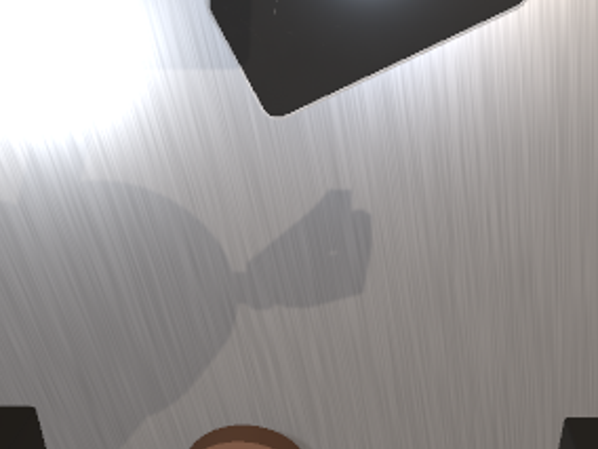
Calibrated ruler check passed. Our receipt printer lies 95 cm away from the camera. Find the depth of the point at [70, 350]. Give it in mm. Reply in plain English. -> Close to 450 mm.
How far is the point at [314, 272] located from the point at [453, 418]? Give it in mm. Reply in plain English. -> Roughly 141 mm in a straight line.
